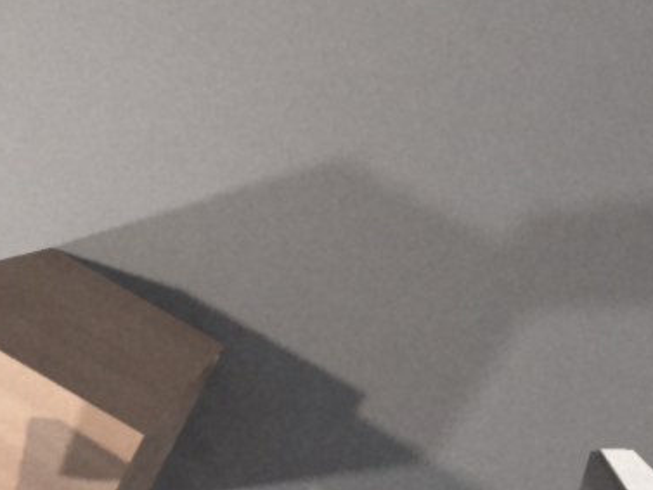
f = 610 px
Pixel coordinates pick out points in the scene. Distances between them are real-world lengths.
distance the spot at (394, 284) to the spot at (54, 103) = 8.2 cm
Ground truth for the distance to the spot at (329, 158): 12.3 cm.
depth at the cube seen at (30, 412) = 8.8 cm
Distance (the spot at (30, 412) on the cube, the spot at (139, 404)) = 1.6 cm
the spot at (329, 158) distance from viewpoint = 12.3 cm
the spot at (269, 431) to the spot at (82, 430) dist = 5.3 cm
